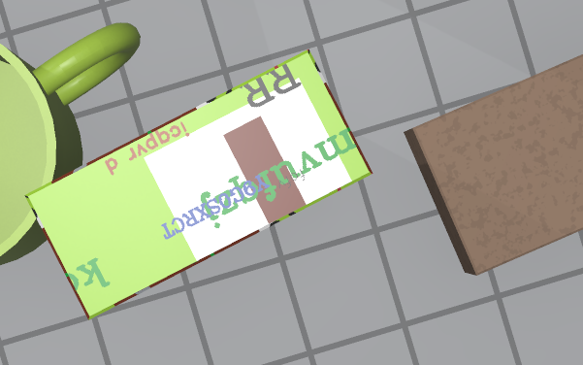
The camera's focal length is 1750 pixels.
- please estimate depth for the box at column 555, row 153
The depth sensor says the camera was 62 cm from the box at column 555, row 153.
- 62 cm.
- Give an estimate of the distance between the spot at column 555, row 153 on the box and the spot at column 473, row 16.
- Approximately 6.6 cm.
